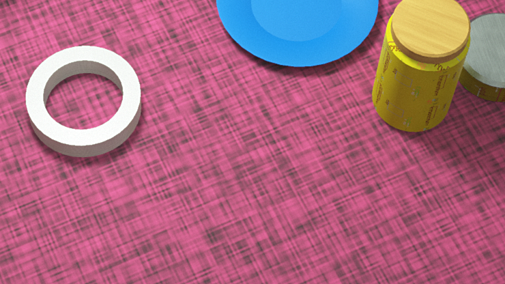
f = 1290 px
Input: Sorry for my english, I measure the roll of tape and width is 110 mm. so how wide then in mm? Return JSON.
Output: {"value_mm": 110}
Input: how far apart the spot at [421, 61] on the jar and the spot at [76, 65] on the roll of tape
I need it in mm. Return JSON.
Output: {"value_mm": 348}
